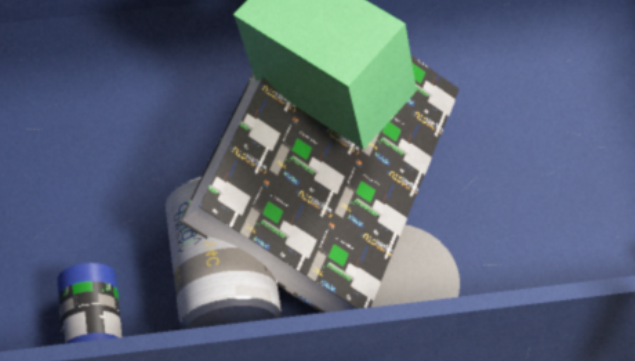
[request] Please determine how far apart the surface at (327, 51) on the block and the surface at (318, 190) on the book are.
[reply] approx. 120 millimetres
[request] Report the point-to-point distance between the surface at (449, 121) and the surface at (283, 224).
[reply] approx. 215 millimetres
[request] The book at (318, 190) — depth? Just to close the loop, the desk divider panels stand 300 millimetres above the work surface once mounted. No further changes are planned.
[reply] approx. 1195 millimetres
